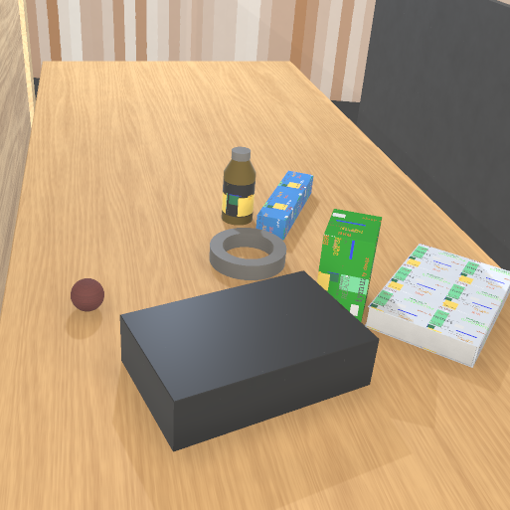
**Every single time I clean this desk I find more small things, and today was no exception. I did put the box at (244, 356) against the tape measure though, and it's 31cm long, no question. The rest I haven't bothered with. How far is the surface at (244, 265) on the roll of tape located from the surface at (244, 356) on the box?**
Straight line: 31.2cm.

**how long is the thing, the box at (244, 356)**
It's 31cm long.

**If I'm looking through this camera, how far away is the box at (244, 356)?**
Depth: 84.6cm.

